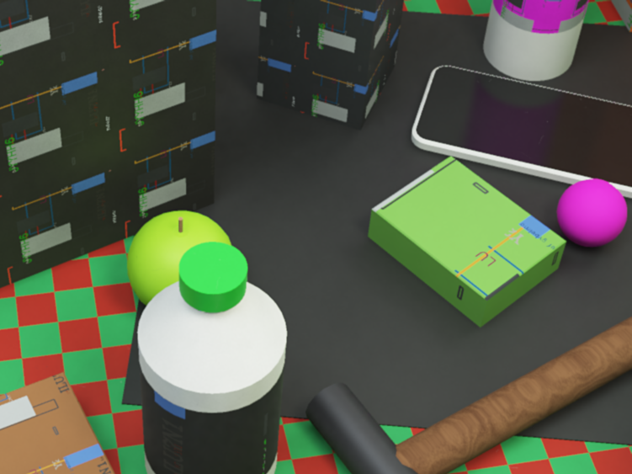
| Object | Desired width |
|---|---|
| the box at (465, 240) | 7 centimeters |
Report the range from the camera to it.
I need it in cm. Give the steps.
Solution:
True span ≈ 9.4 cm
Edge pixels: (403, 187), (529, 289)
Span in the image = √((529 − 403)² + (289 − 187)²) = 162 px
Focal length ≈ 1380 px
Depth = focal length × true span / span in the image = 1380 × 9.4 / 162 = 80.1 cm
